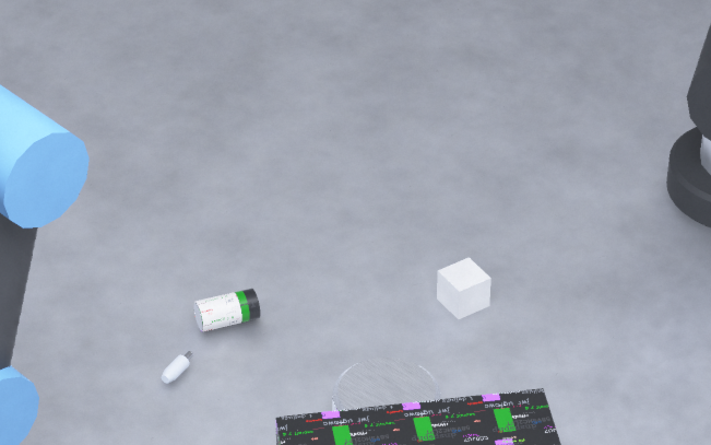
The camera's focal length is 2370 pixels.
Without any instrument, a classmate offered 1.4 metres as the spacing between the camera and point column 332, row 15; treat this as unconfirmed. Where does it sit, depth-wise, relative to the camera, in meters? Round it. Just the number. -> 2.3
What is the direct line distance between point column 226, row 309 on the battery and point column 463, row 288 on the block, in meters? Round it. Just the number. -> 0.2
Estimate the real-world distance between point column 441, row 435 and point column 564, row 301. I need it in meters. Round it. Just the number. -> 0.3
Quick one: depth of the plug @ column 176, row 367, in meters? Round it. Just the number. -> 1.9
